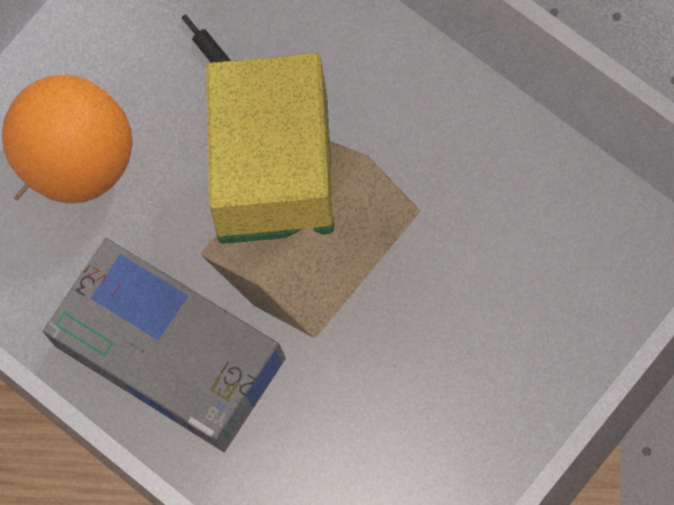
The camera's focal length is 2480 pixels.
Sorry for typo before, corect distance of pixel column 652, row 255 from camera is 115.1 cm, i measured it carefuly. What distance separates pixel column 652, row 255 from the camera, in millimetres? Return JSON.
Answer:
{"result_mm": 1151}
